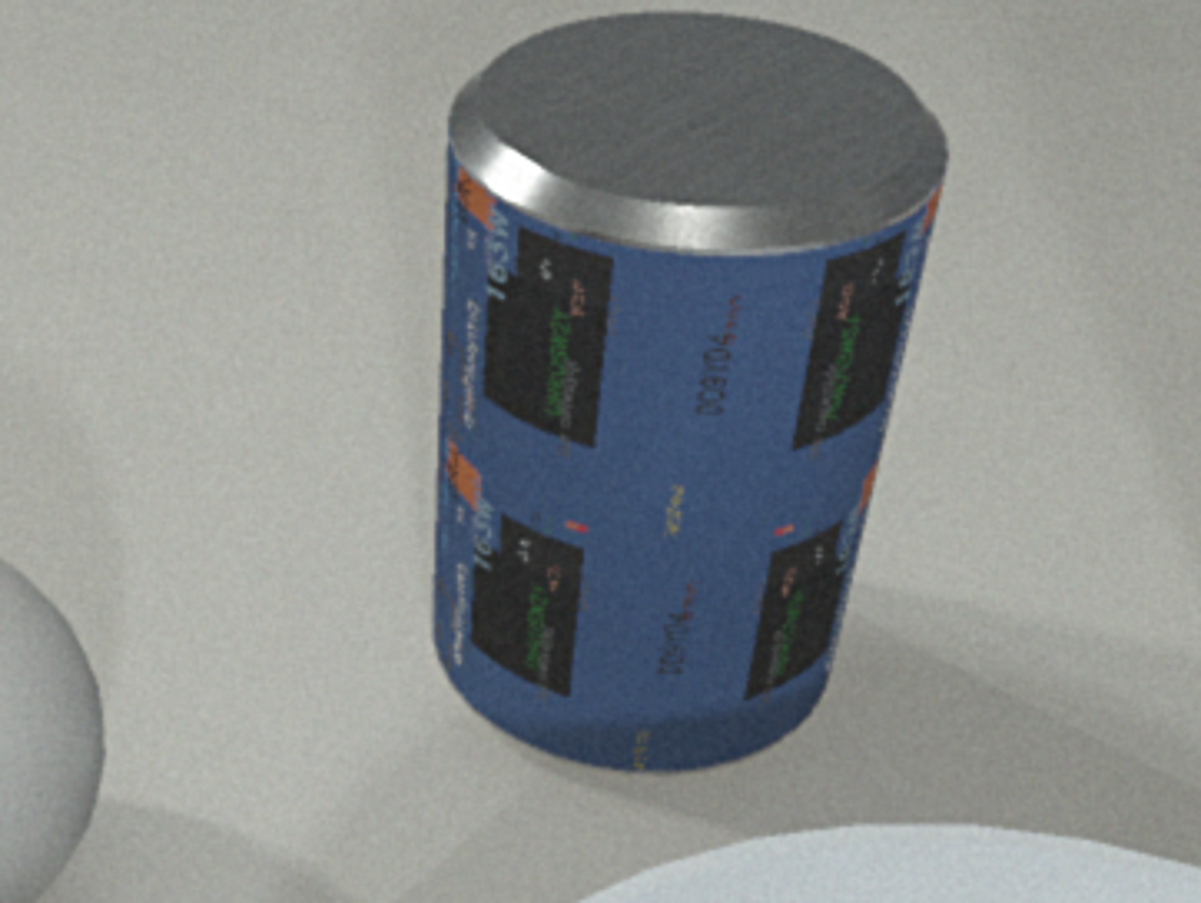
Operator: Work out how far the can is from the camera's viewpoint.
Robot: 25.4 cm
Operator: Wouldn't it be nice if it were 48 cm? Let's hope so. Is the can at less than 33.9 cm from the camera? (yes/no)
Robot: yes
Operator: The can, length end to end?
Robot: 12.5 cm
